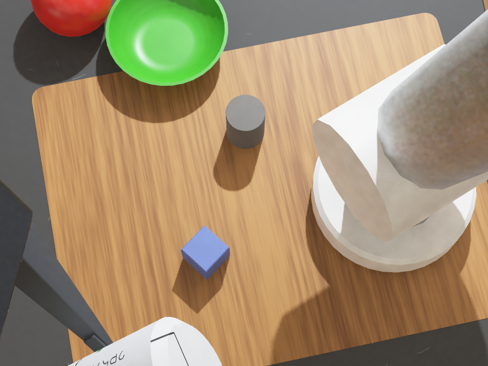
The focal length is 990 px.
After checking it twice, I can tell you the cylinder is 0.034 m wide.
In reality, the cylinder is 0.034 m wide.
